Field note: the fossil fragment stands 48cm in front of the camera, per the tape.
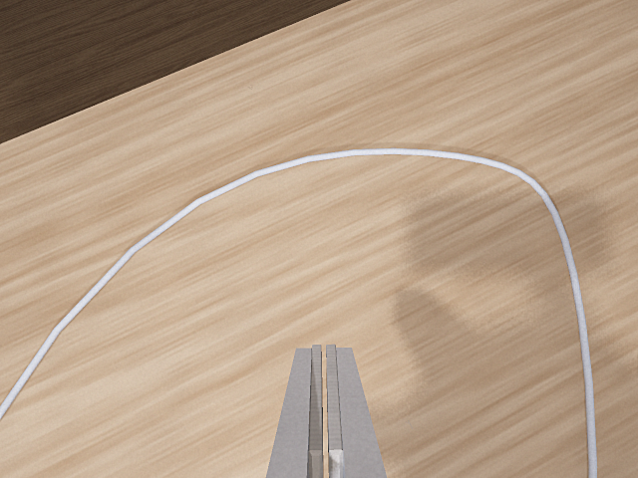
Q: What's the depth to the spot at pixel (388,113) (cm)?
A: 27.3
